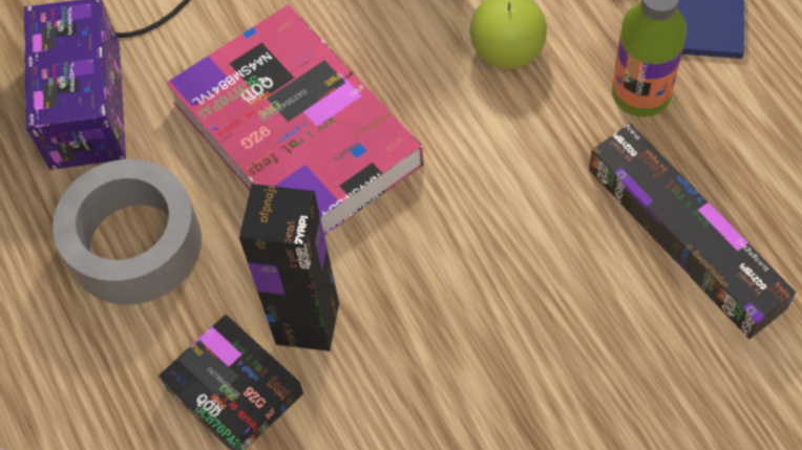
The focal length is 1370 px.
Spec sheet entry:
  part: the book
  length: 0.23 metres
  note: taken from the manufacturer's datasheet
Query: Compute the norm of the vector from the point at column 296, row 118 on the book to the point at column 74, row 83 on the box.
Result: approximately 0.218 metres
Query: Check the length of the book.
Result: 0.23 metres
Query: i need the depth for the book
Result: approximately 1.381 metres
